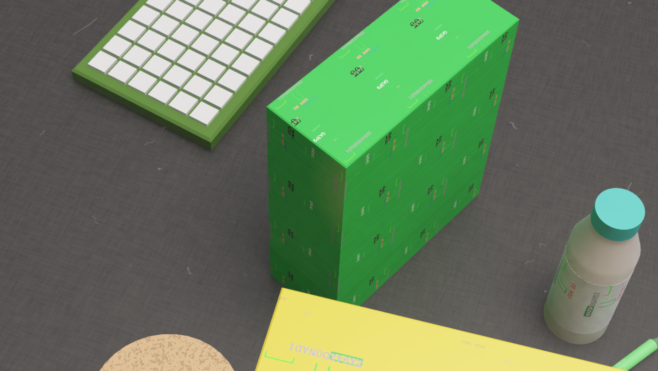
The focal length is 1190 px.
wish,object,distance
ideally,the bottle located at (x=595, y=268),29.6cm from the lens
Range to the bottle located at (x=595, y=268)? About 73.5cm from the camera.
